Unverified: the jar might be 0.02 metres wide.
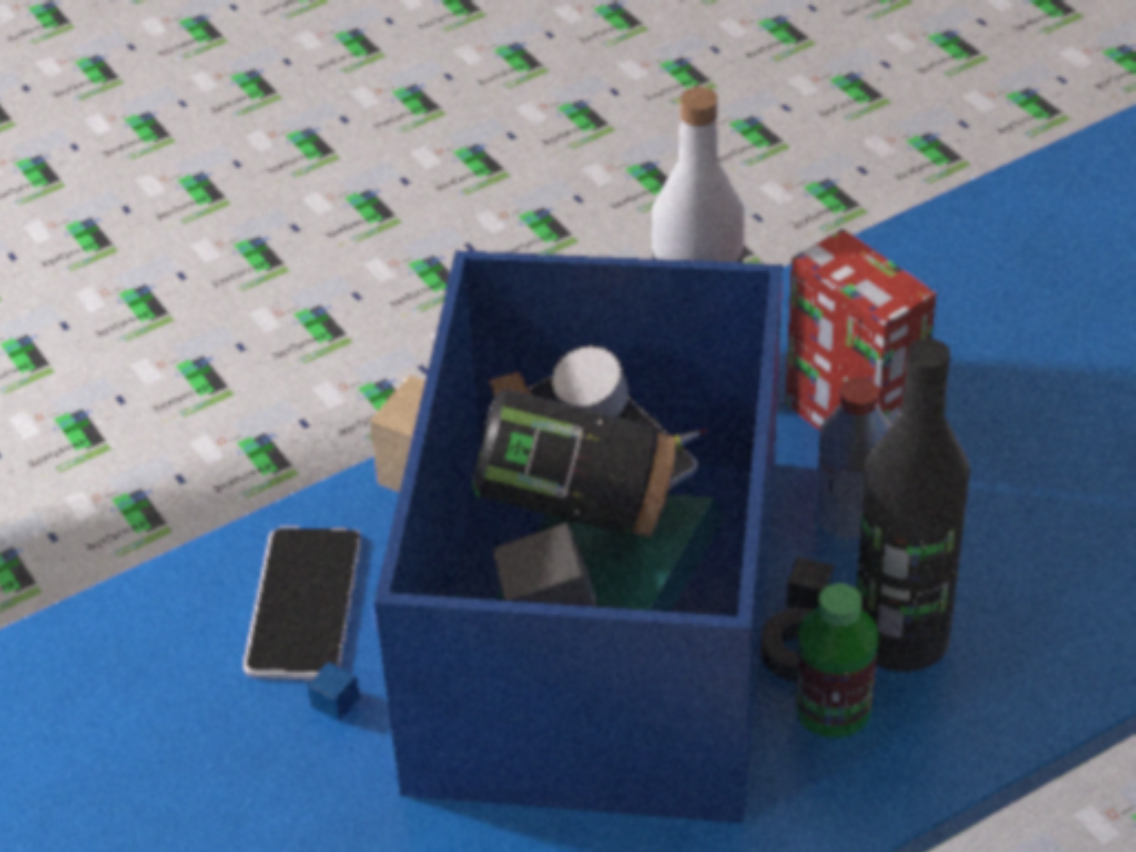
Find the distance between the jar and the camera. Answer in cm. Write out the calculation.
Physical size ≈ 8.2 cm
Opposite edges: (561, 518), (589, 411)
Size in pixels = √((589 - 561)² + (518 - 411)²) = 111 px
Focal length ≈ 2440 px
Depth = focal length · physical size / size in pixels = 2440 · 8.2 / 111 = 180.3 cm
